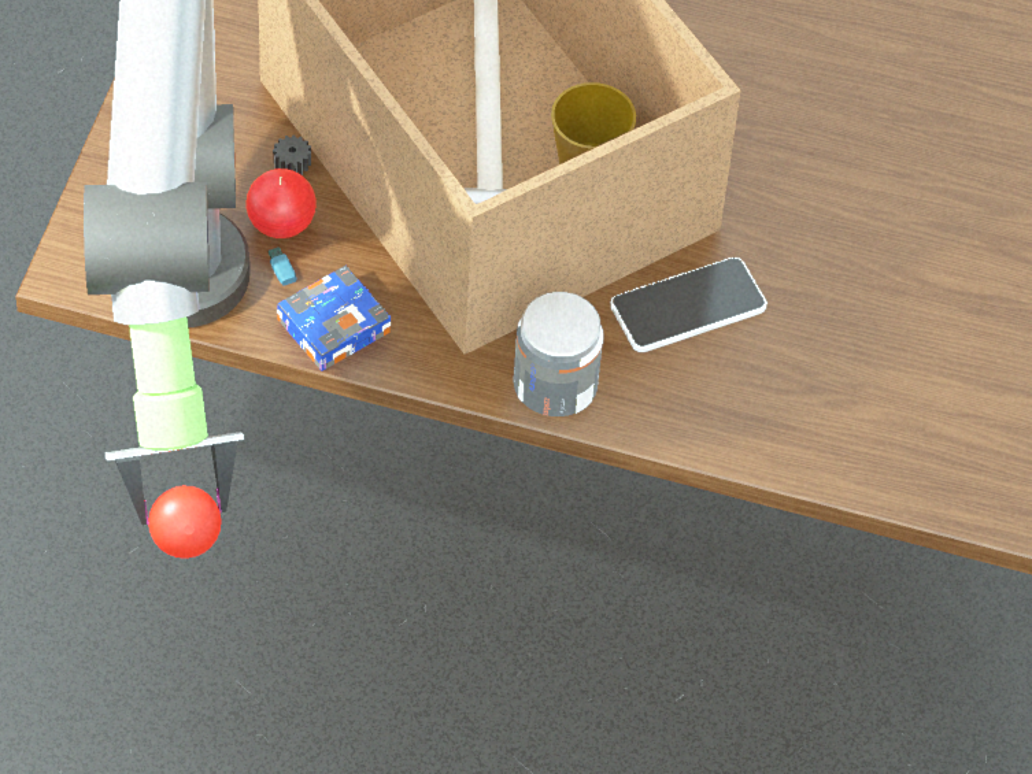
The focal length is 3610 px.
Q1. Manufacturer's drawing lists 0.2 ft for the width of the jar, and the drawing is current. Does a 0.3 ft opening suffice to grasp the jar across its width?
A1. Yep

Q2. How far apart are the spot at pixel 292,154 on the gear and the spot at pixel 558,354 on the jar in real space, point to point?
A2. 1 ft

